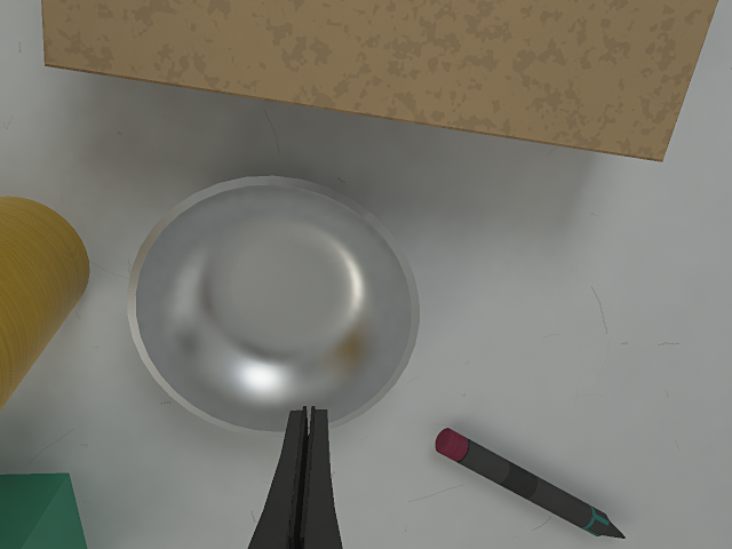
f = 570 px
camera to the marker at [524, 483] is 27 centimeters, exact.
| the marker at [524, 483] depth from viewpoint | 27 centimeters |
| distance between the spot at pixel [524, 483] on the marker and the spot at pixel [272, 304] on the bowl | 15 centimeters |
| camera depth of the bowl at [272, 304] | 24 centimeters |
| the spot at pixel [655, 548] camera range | 30 centimeters |
